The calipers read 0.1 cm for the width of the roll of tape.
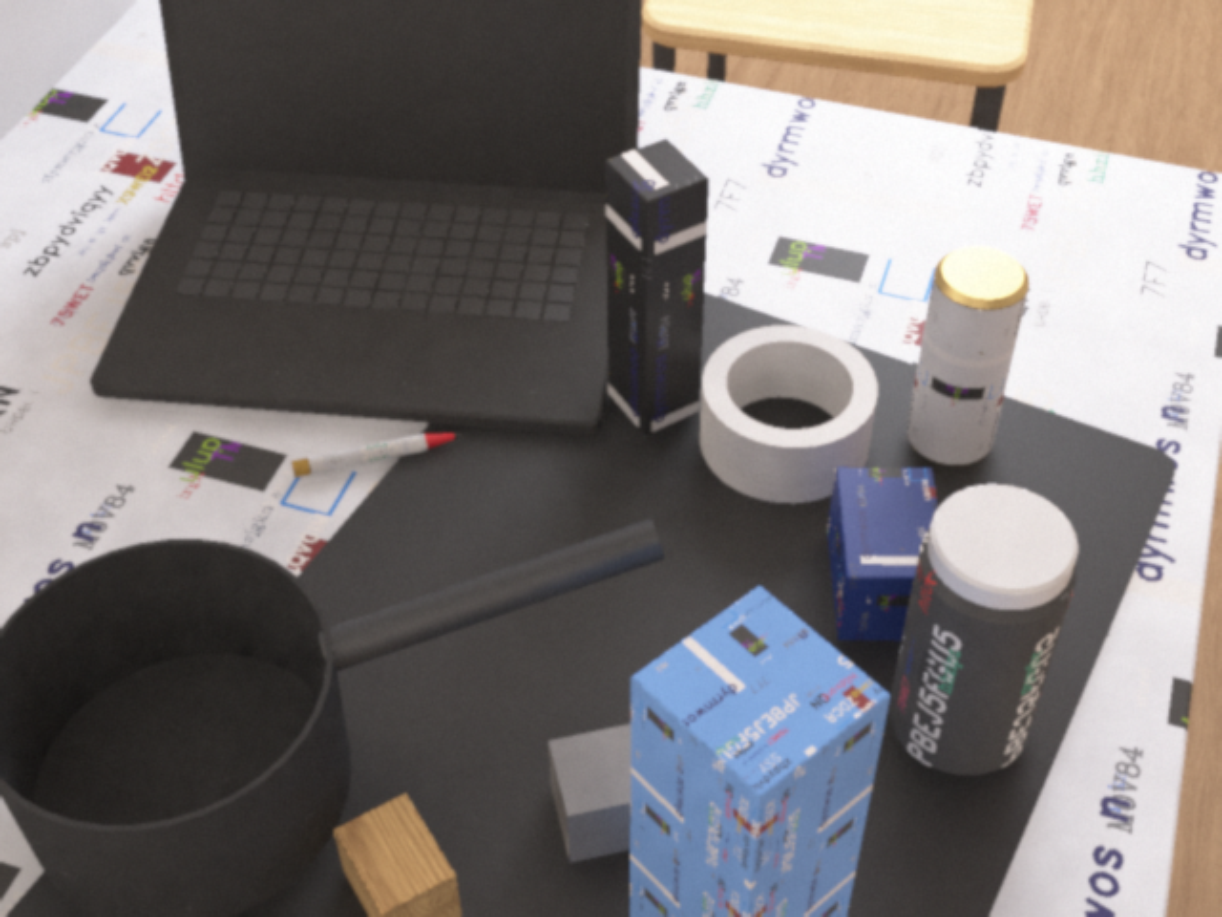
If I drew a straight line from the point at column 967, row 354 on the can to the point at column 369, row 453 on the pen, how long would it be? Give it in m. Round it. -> 0.36 meters.
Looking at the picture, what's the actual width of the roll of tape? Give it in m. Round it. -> Roughly 0.1 meters. The 0.1 cm figure must have the wrong number or unit.
